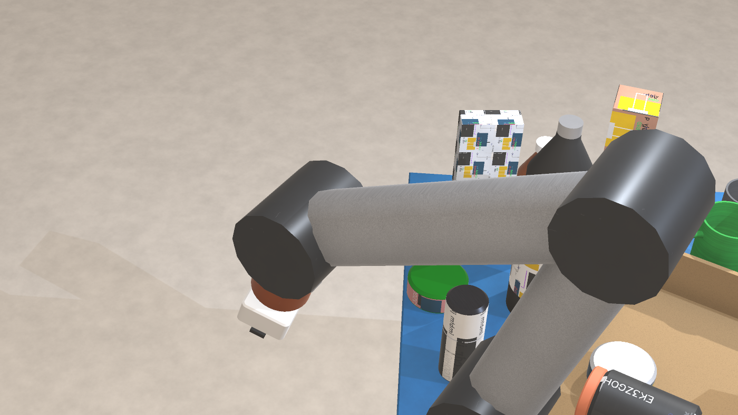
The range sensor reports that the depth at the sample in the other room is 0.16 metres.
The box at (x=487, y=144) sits 1.6 metres from the camera.
